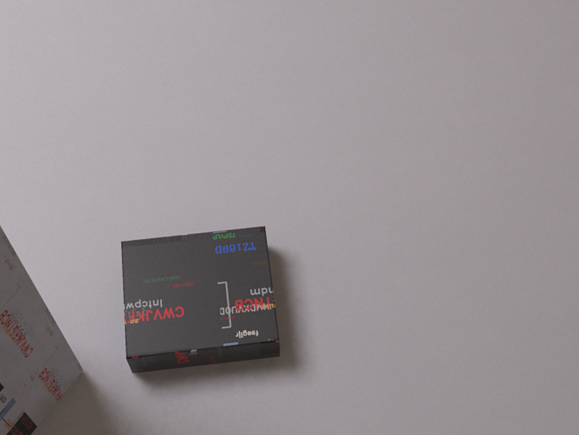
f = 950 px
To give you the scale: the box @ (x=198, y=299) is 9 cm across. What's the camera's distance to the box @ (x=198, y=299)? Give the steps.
Physical size ≈ 9.0 cm, as given
Edge pixels: (123, 307), (273, 291)
Size in the image = √((273 − 123)² + (307 − 291)²) = 151 px
Depth = focal length × physical size / size in the image = 950 × 9.0 / 151 = 56.6 cm
